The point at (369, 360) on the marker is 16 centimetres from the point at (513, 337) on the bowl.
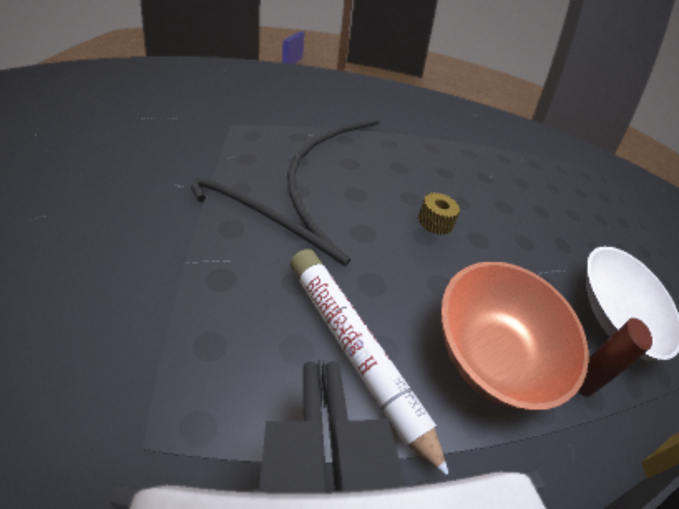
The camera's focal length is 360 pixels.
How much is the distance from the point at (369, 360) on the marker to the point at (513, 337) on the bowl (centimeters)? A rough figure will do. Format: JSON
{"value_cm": 16}

